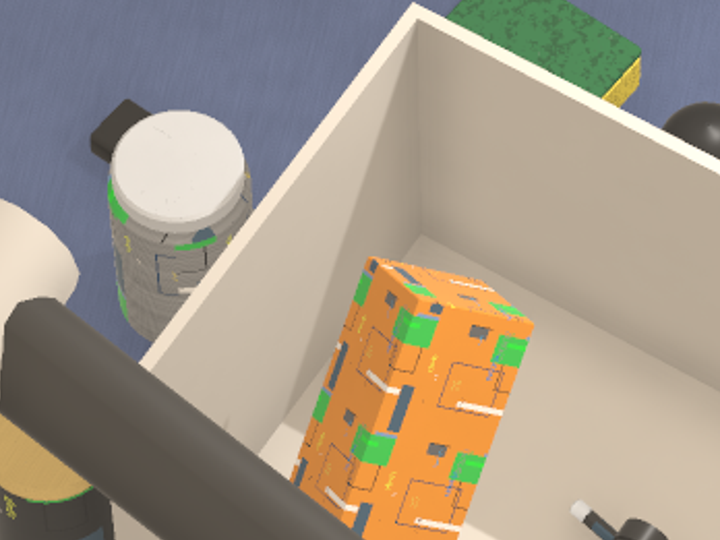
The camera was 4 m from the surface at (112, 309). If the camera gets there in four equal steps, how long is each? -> 1 m
